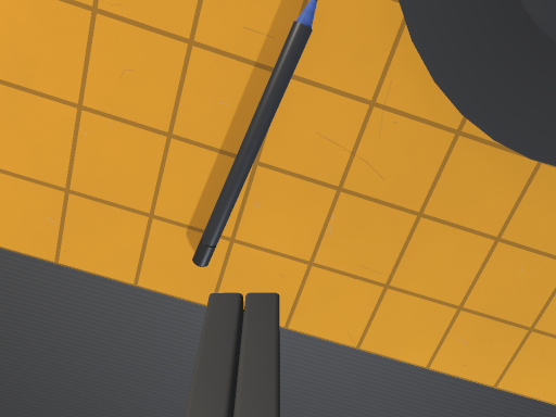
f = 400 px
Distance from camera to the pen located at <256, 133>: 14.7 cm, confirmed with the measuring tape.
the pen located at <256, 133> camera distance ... 14.7 cm
